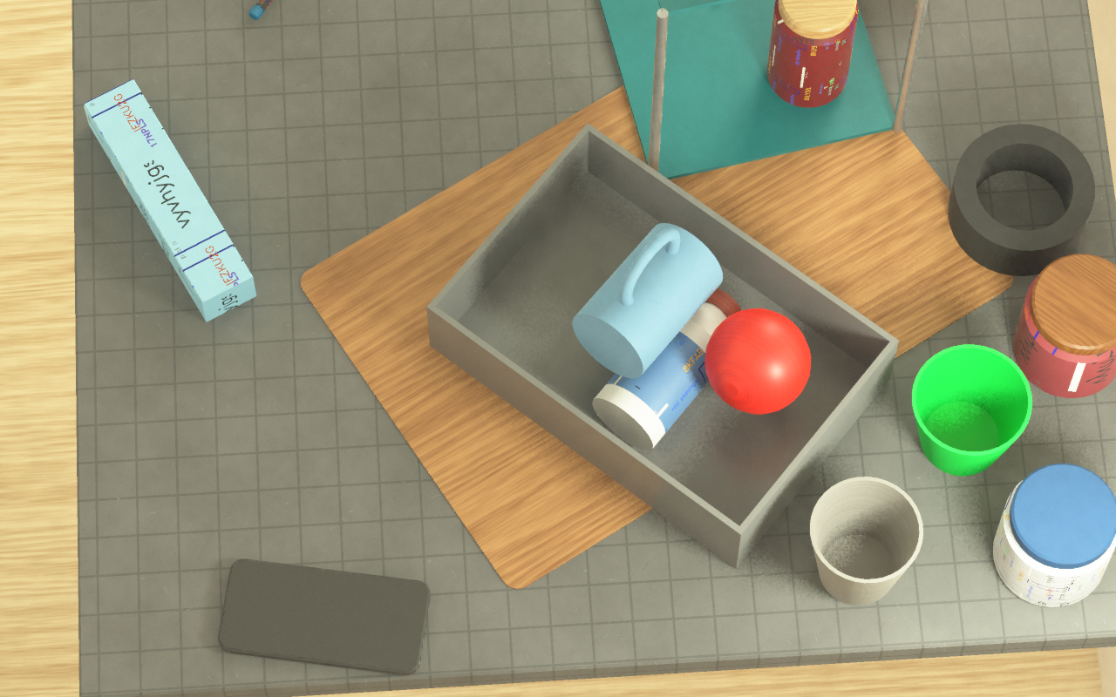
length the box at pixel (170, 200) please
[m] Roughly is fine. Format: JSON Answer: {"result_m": 0.2}
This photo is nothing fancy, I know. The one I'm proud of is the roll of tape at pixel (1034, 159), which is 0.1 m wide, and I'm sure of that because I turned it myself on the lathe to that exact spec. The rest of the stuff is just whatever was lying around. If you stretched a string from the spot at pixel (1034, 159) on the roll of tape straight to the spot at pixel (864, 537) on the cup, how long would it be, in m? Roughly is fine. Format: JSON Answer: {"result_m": 0.3}
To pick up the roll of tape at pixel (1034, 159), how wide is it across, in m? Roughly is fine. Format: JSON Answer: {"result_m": 0.1}
